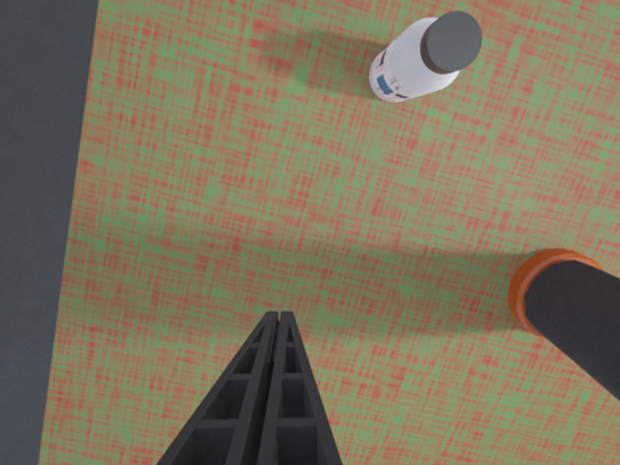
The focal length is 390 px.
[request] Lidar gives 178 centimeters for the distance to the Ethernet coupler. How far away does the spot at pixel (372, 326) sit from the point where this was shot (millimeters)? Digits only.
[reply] 398
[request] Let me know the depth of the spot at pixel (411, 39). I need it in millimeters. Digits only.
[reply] 236
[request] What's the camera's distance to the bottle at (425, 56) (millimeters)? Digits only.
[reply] 219
